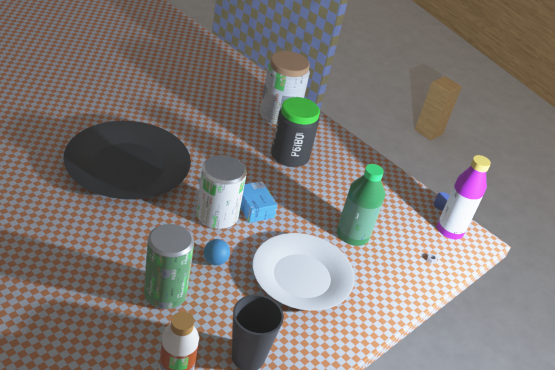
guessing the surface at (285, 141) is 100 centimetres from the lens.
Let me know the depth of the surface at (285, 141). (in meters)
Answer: around 1.331 m
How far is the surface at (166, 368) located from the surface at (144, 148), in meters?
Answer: around 0.509 m
